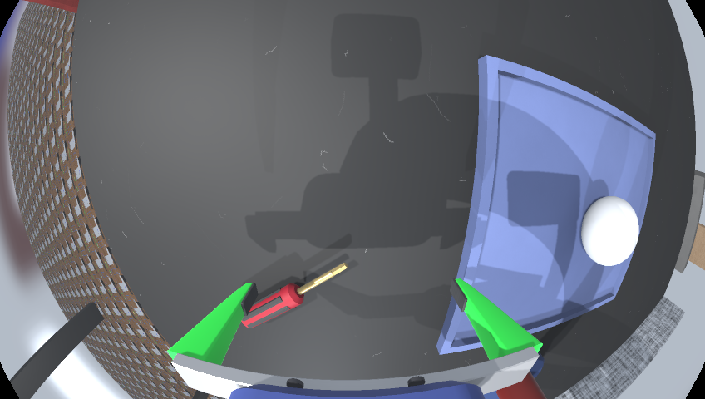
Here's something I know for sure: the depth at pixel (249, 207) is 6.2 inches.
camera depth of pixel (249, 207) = 6.2 inches
